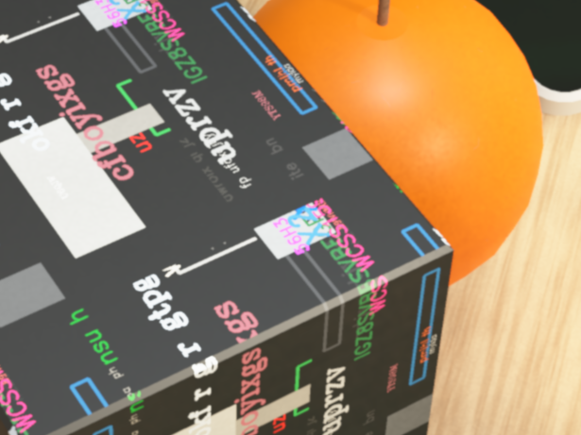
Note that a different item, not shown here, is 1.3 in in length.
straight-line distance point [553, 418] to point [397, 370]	7 in
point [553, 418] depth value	18 in
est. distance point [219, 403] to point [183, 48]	2.3 in
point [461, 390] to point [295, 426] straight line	7.2 in
